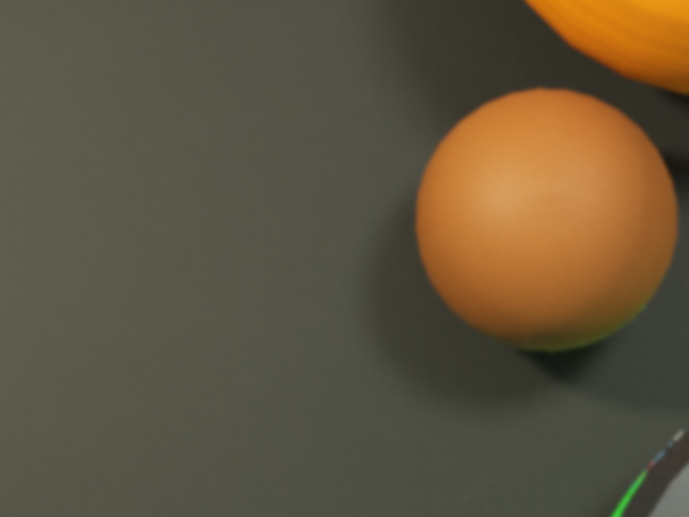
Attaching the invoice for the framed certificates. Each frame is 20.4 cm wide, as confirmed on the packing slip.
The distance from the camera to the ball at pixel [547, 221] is 31.8 cm.
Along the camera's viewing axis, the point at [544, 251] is 31.8 cm out.
